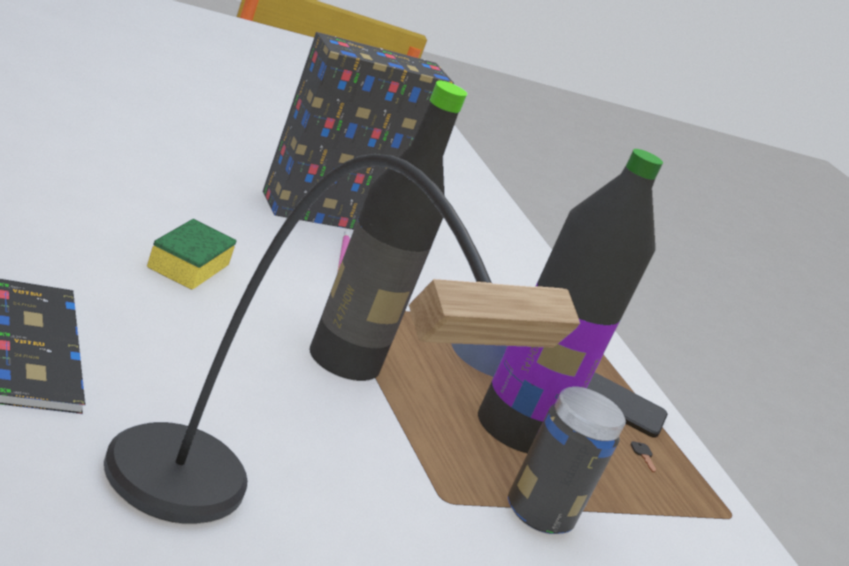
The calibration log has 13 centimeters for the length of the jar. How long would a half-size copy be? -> 6.5 centimeters
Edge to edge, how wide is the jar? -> Roughly 6.3 centimeters
